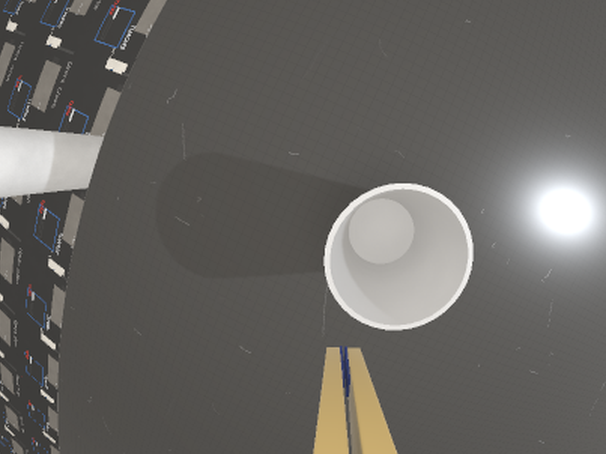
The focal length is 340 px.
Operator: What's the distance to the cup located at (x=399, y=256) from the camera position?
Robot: Maybe 10.2 inches.
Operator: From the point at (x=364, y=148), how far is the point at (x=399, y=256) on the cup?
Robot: Somewhere around 3.5 inches.
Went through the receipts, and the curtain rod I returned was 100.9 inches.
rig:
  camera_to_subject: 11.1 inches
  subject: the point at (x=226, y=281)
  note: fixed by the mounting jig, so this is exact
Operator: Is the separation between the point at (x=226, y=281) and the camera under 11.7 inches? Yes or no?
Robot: Yes
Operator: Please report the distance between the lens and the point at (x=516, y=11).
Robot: 8.5 inches from the camera.
